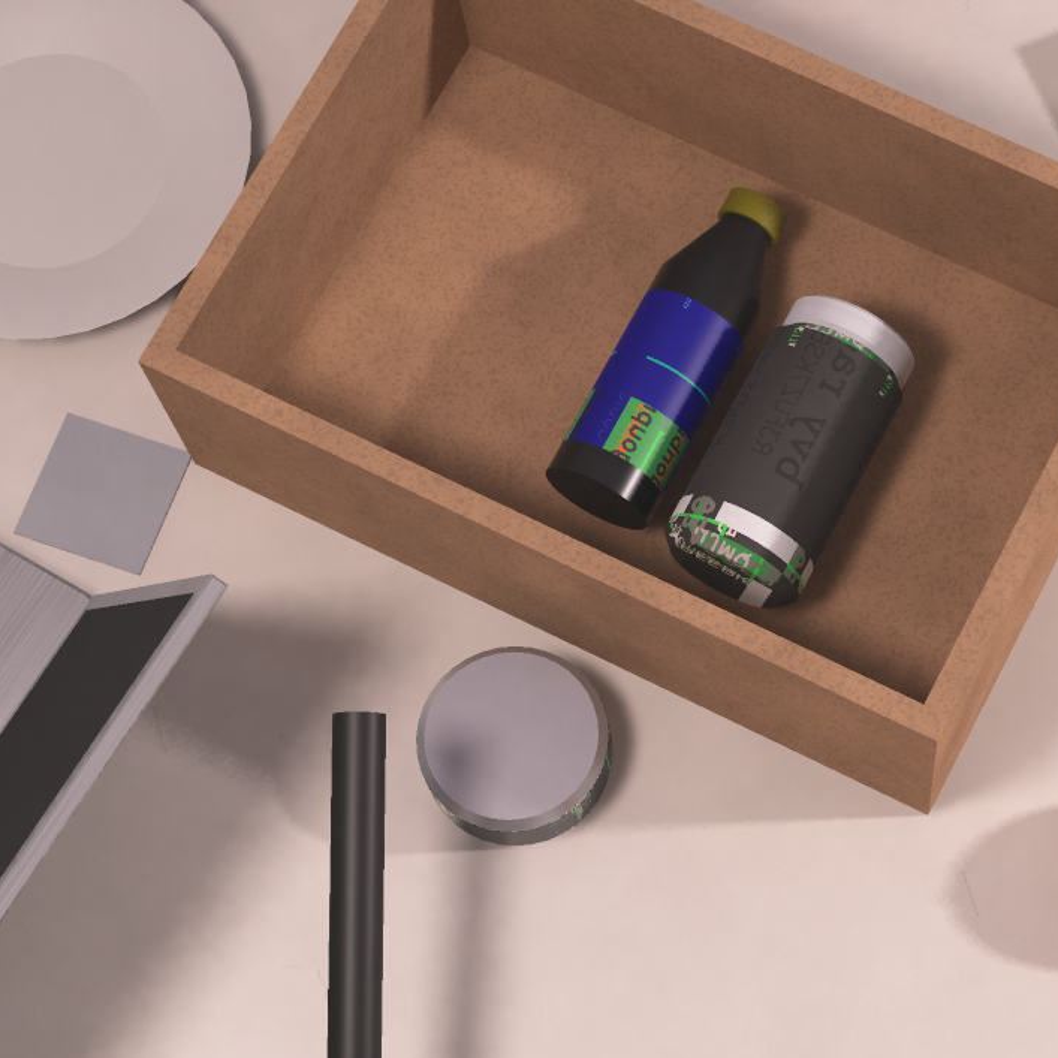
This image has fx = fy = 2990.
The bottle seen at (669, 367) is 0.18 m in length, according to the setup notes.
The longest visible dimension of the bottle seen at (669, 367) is 0.18 m.
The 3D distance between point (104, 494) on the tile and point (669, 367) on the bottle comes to 0.29 m.
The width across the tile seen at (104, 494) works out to 0.07 m.
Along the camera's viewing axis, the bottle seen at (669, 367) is 1.44 m out.
